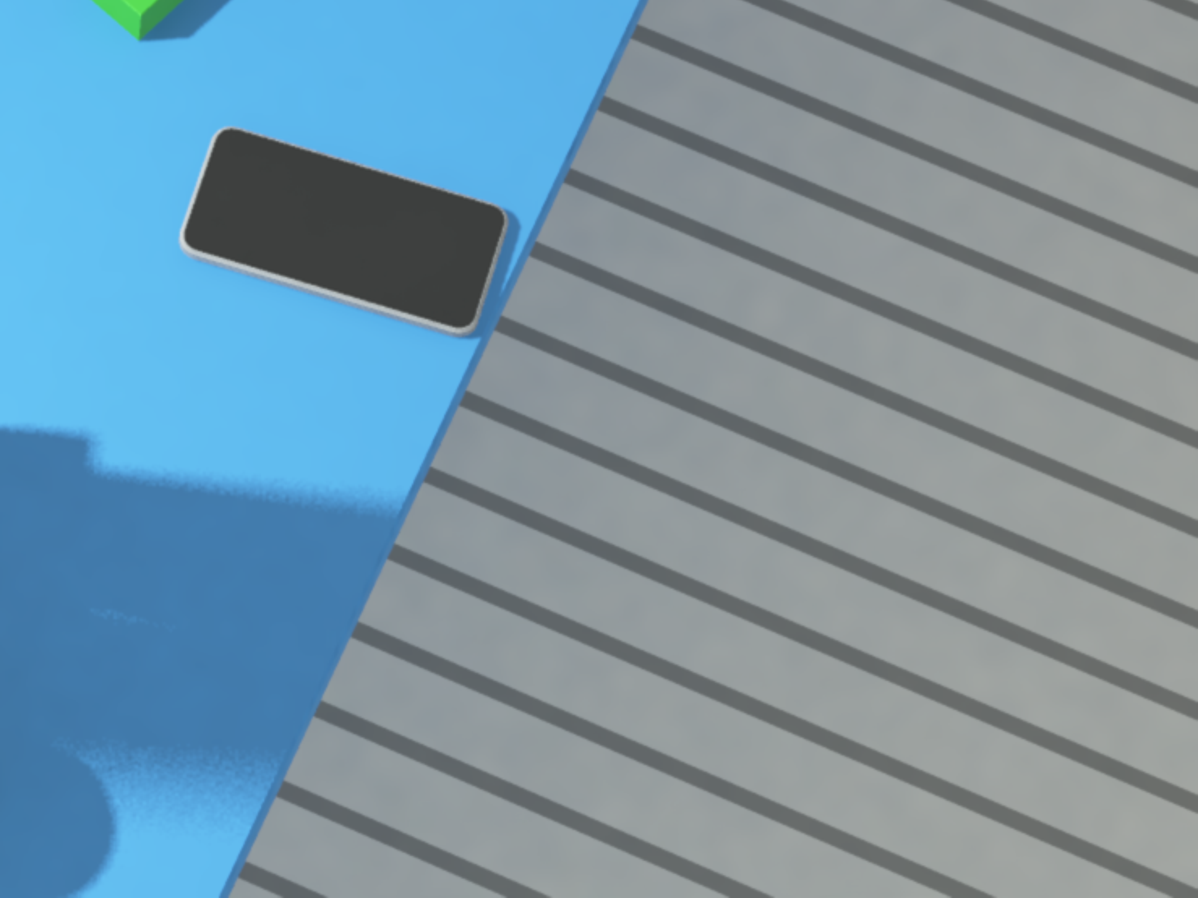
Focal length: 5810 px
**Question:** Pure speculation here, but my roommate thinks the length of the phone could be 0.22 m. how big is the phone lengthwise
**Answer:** 0.16 m

